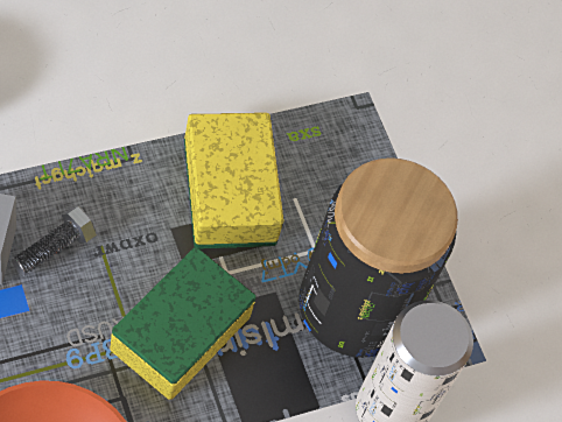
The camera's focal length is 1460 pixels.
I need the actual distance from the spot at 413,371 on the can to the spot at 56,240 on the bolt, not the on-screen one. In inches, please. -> ~11.4in
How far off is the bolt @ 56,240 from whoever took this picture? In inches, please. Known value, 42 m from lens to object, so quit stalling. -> About 41.5in, going by the photo. Is 42 m a typo?
